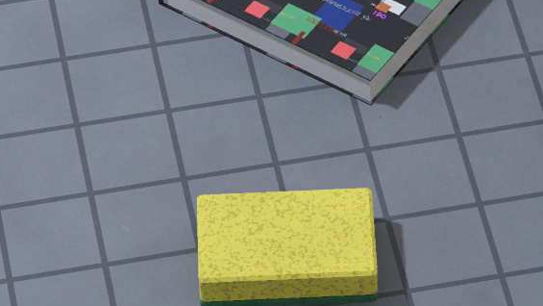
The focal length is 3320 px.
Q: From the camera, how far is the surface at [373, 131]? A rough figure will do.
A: 2 meters
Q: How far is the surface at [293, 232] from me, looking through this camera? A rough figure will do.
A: 1.9 meters
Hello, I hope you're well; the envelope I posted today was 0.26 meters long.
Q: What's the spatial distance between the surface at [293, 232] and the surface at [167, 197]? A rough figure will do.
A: 0.1 meters
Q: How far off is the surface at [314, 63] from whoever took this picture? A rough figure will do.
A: 2.1 meters
